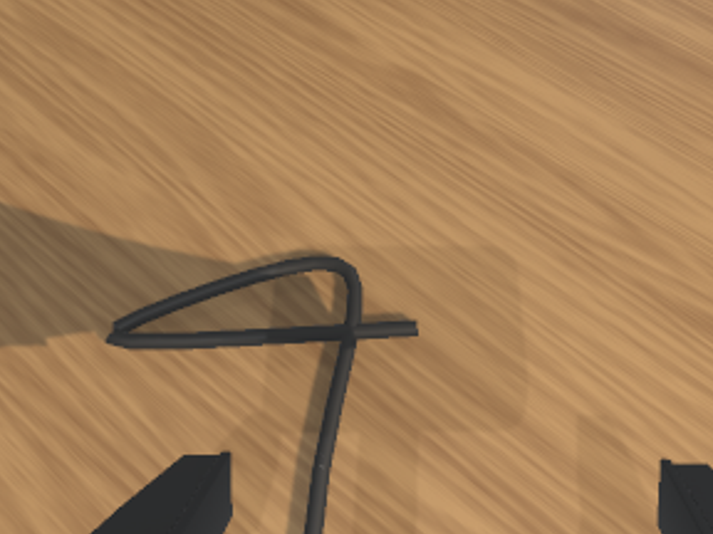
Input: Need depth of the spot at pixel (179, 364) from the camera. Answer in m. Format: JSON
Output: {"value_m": 0.198}
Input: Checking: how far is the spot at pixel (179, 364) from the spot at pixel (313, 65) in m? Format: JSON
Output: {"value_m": 0.11}
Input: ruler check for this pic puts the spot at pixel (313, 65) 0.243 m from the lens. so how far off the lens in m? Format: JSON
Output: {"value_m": 0.243}
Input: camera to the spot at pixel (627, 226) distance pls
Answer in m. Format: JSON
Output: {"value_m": 0.209}
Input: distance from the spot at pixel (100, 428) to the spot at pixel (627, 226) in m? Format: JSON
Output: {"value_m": 0.156}
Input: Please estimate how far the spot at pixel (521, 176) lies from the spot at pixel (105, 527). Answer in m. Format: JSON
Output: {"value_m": 0.153}
